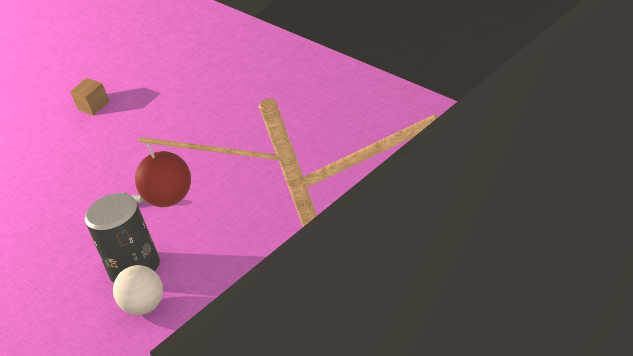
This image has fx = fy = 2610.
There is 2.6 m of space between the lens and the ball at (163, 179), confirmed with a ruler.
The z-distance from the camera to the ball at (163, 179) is 2.6 m.
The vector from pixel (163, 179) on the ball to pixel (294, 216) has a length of 0.45 m.
